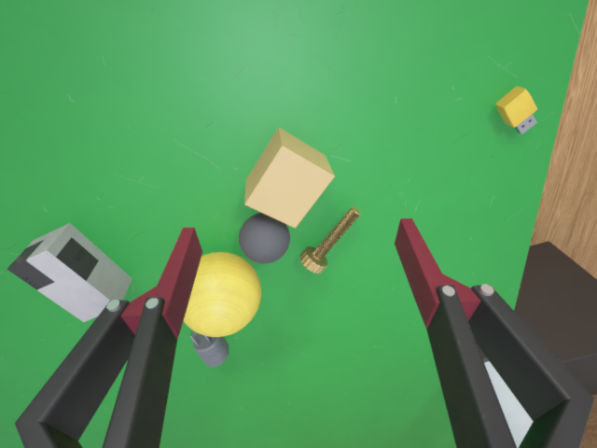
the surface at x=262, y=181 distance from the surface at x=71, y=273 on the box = 16 centimetres
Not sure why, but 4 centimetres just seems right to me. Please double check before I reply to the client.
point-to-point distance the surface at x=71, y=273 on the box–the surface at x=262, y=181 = 16 centimetres
